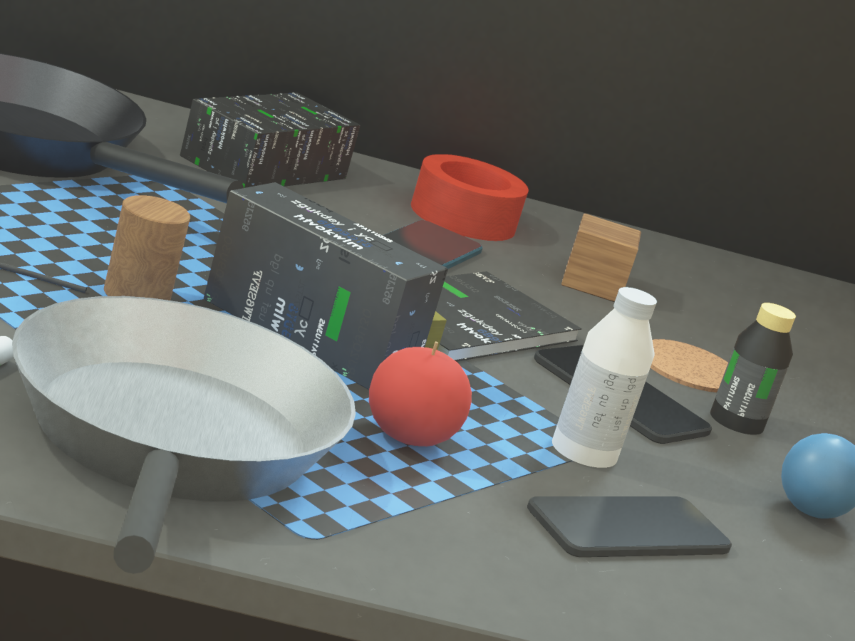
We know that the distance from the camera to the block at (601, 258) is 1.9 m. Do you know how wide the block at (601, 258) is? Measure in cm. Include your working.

Depth ≈ 190.0 cm (from the question)
Opposite edges: (572, 249), (631, 268)
Size in the image = √((631 - 572)² + (268 - 249)²) = 62 px
Focal length ≈ 1790 px
True size = depth · size in the image / focal length = 190.0 · 62 / 1790 = 6.6 cm
